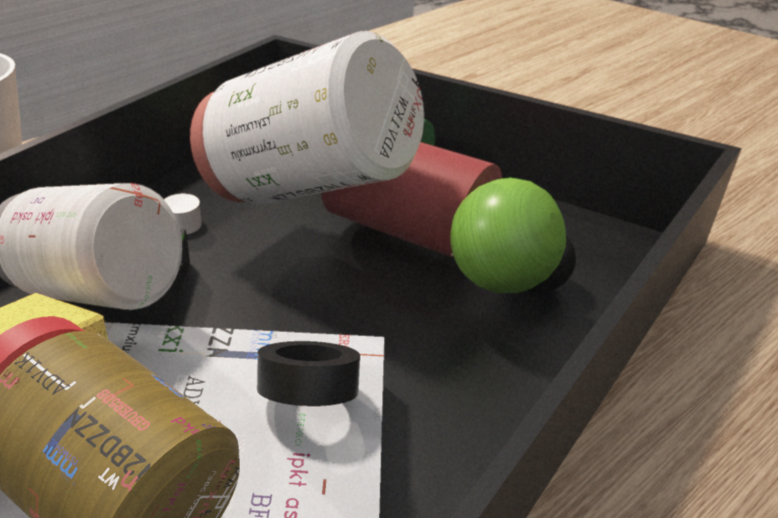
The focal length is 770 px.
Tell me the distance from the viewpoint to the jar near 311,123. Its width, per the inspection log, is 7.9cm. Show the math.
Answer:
Real span = 7.9 cm, as given
Edge pixels: (283, 60), (331, 189)
Span in pixels = sqrt((331 - 283)^2 + (189 - 60)^2) = 138 px
Distance = focal length * real span / span in pixels = 770 * 7.9 / 138 = 44.1 cm
